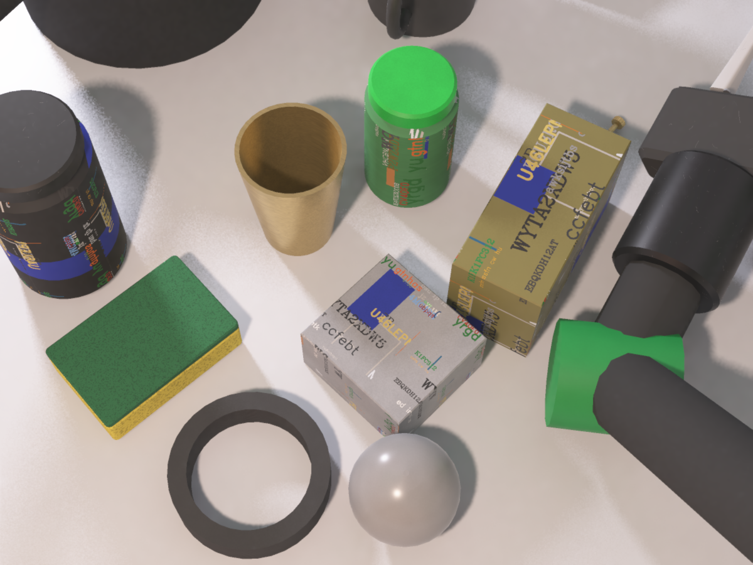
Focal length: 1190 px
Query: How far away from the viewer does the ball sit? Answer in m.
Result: About 0.673 meters.
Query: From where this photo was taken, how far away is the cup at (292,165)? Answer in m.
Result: About 0.8 meters.
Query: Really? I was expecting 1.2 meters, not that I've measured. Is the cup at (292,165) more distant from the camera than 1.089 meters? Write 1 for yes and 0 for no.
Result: 0
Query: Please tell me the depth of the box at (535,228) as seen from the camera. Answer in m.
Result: About 0.733 meters.
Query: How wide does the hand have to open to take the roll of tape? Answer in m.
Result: About 0.098 meters.
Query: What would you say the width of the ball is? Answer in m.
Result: About 0.065 meters.
